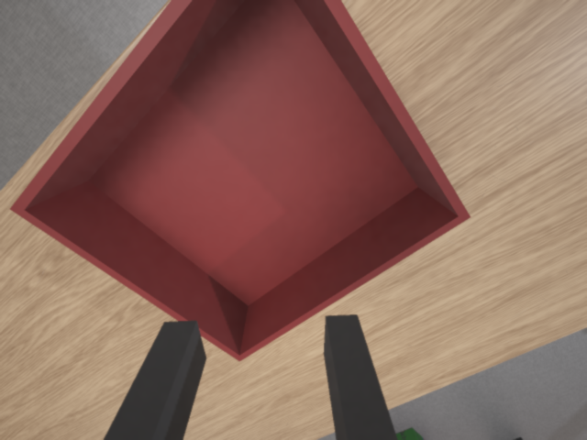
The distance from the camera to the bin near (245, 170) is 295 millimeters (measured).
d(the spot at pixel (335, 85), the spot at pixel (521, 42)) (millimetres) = 182
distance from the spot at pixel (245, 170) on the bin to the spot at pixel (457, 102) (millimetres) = 237
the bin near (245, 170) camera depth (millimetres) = 295
